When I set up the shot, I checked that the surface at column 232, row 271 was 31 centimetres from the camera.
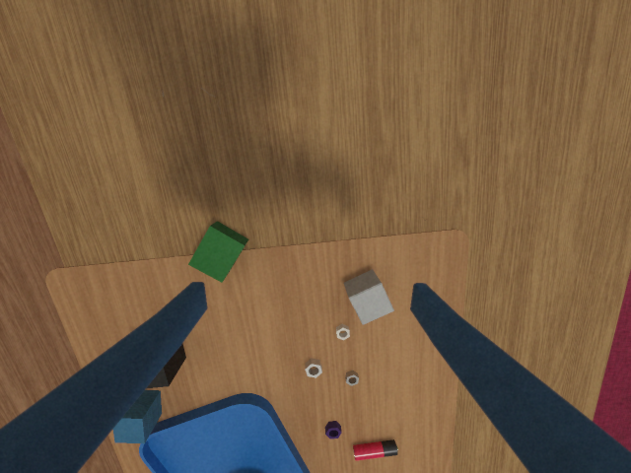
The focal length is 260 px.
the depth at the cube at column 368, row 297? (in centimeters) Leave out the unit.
28.3
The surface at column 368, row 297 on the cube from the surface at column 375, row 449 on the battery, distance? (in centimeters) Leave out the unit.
27.1
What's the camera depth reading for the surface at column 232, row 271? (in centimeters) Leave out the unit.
31
